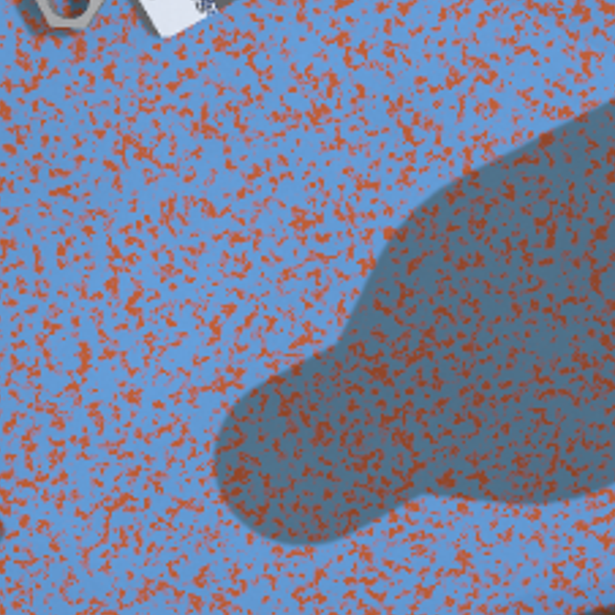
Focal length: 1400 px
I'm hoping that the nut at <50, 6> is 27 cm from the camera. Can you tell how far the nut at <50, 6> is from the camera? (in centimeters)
23.2
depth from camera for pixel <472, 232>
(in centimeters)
24.6
